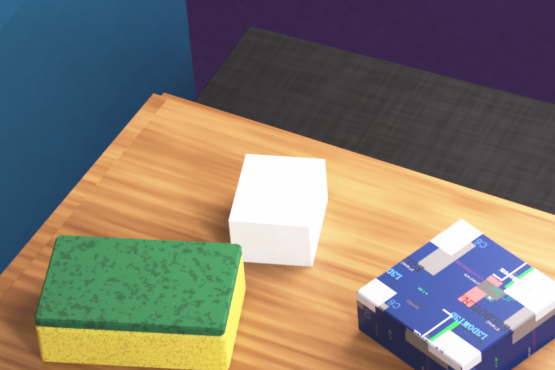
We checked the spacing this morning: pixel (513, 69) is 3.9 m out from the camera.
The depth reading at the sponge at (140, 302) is 1.68 m.
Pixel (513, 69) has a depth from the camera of 3.9 m.
